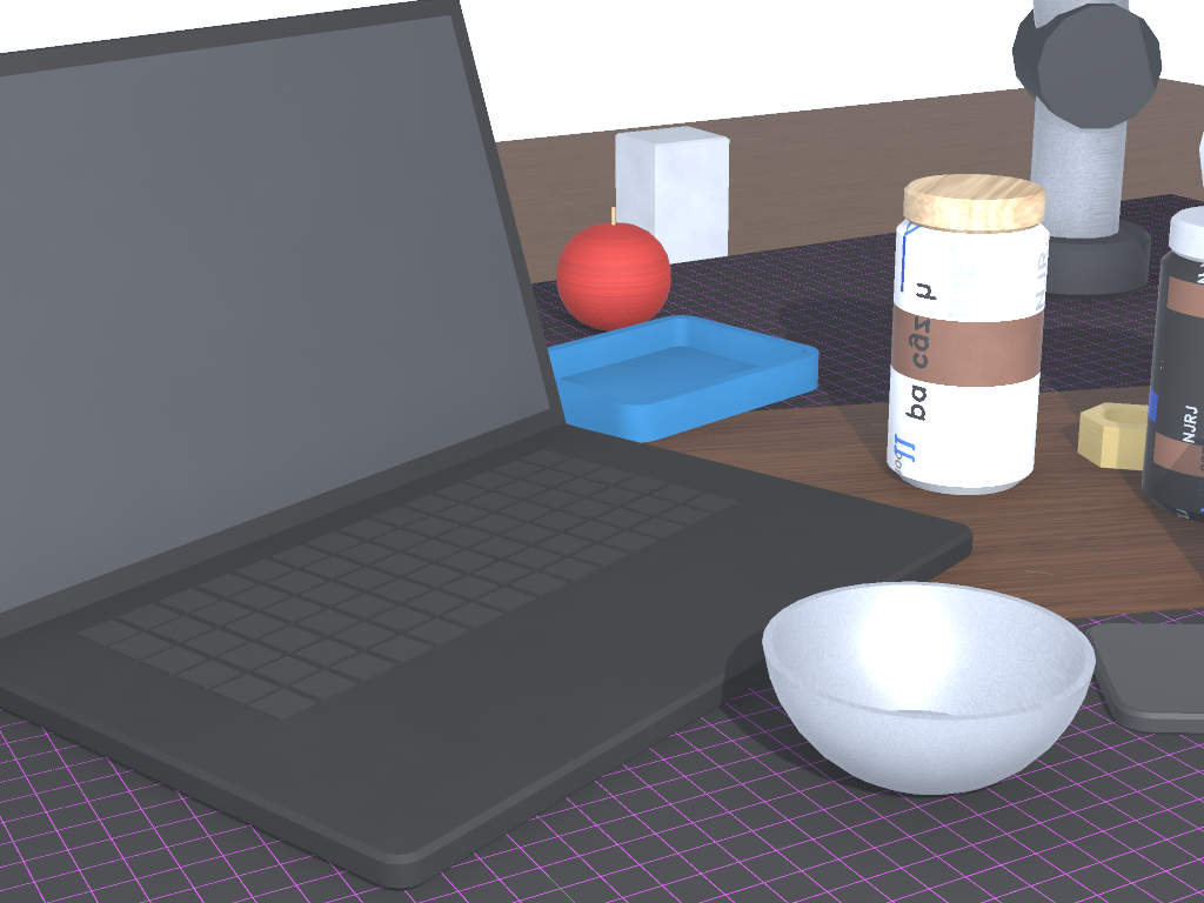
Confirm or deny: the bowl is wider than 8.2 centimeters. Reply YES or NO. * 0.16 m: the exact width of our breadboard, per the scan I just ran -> YES.
